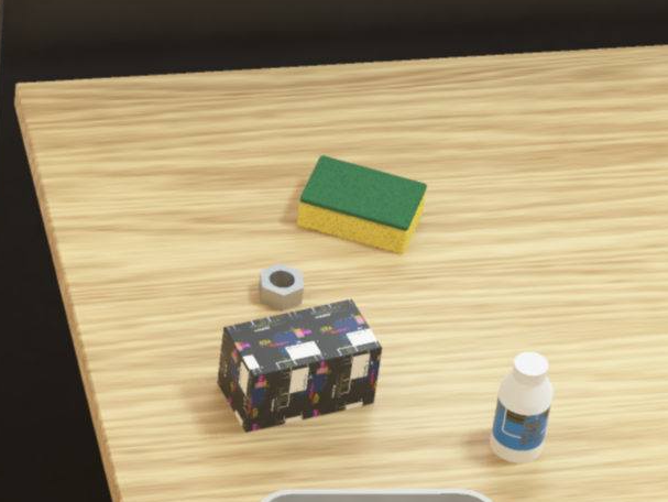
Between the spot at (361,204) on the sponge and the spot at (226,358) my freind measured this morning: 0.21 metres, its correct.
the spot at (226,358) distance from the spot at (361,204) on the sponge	0.21 metres.
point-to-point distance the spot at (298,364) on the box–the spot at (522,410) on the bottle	0.16 metres.
